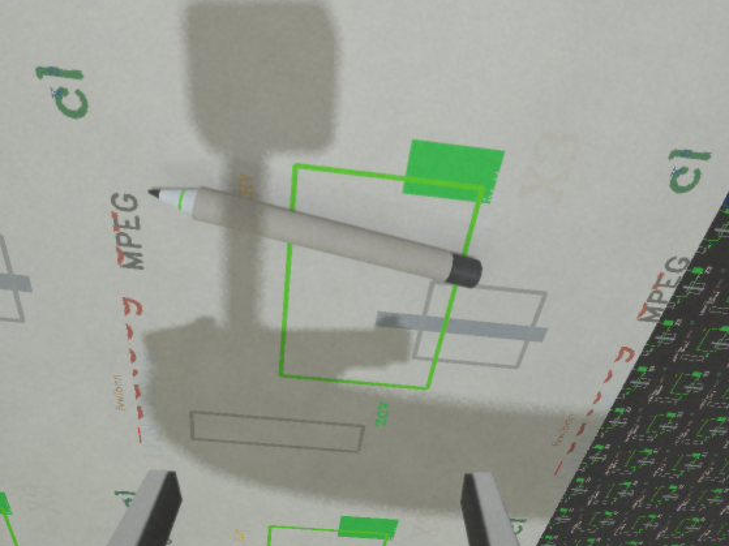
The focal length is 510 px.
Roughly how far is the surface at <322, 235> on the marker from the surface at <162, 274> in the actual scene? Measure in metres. 0.074 m
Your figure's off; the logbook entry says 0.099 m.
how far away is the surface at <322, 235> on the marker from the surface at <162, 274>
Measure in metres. 0.099 m
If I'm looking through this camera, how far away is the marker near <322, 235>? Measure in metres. 0.258 m
